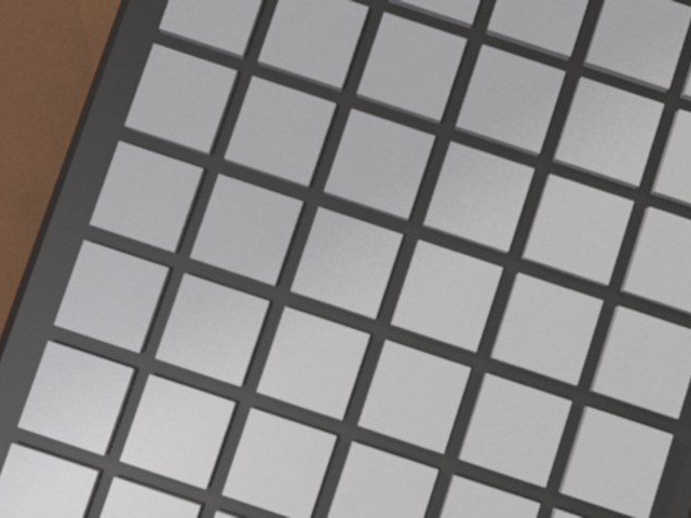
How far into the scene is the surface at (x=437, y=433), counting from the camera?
231 millimetres.

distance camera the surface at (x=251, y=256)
233 millimetres.

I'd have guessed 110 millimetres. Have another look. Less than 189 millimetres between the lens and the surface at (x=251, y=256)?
Nope.

